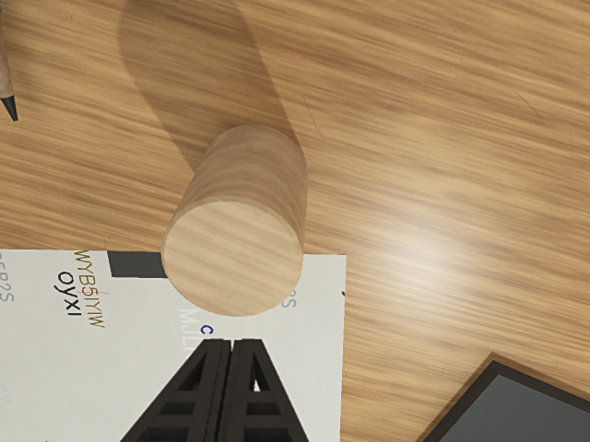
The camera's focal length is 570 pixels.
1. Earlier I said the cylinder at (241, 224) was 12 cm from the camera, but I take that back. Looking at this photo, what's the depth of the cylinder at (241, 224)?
Somewhere near 15.2 cm.
